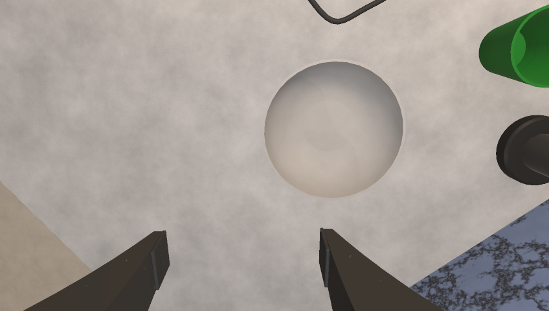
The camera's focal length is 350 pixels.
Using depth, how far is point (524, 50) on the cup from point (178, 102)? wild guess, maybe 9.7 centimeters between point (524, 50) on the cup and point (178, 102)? The vector from point (524, 50) on the cup to point (178, 102) has a length of 43.8 centimeters.
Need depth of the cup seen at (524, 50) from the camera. Relative to the camera, the cup seen at (524, 50) sits at a depth of 43.1 centimeters.
